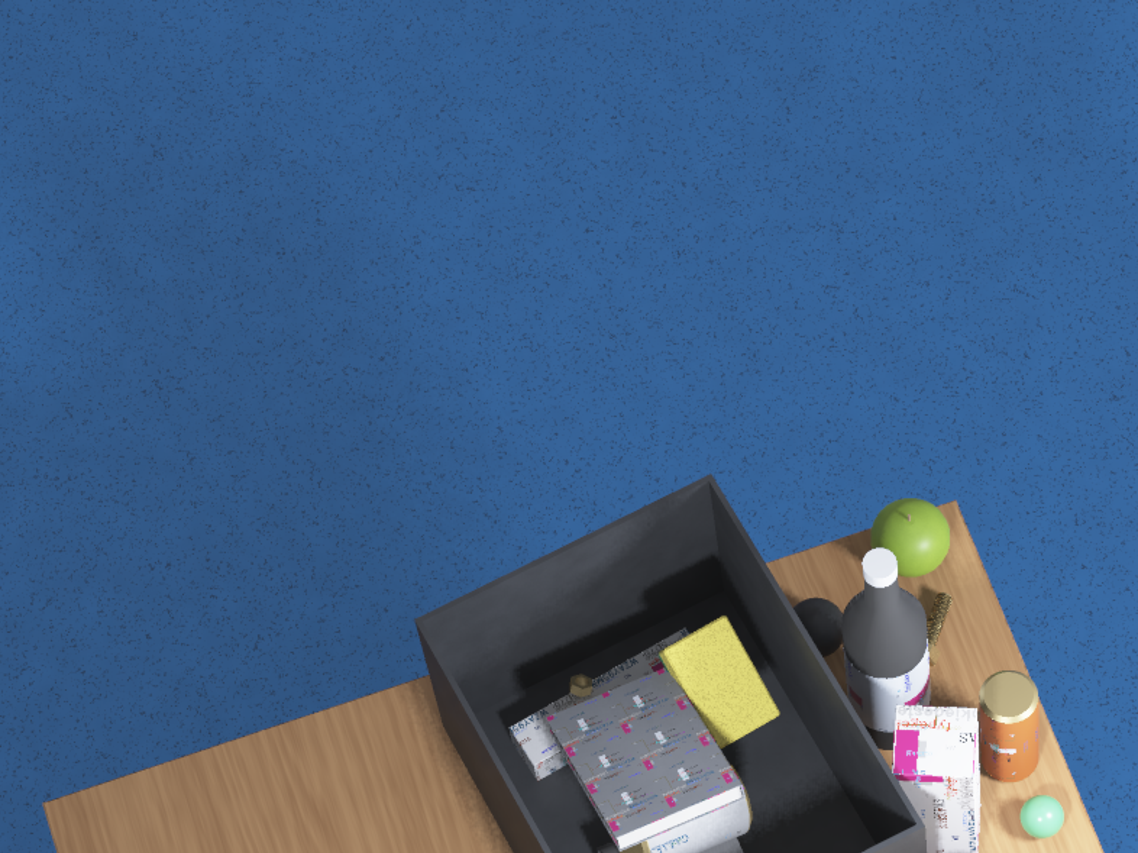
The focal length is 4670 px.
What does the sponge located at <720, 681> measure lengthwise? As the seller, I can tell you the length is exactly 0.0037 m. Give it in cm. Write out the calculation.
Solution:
0.0037 m can't be right, so I'll go by the picture.
Depth ≈ 419.8 cm
Opposite edges: (690, 633), (746, 731)
Size in the image = sqrt((746 - 690)^2 + (731 - 633)^2) = 113 px
Real size = depth * size in the image / focal length = 419.8 * 113 / 4670 = 10.2 cm
